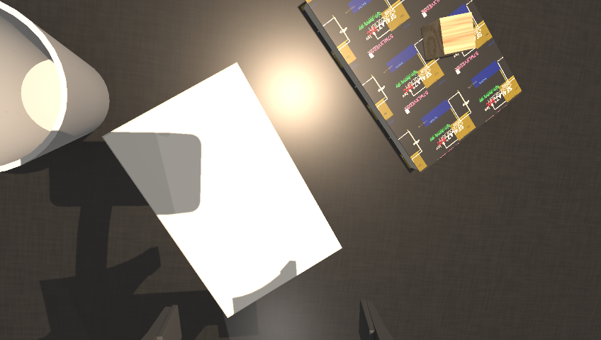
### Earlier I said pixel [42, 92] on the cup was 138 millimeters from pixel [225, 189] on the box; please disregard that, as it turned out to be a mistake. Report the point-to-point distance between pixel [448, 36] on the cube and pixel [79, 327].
The direct distance between pixel [448, 36] on the cube and pixel [79, 327] works out to 385 millimeters.

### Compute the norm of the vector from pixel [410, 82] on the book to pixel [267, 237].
Measured in 3D, the distance from pixel [410, 82] on the book to pixel [267, 237] is 180 millimeters.

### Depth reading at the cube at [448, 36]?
The range from the camera to the cube at [448, 36] is 260 millimeters.

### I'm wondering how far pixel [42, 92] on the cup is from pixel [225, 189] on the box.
The vector from pixel [225, 189] on the box to pixel [42, 92] on the cup has a length of 174 millimeters.

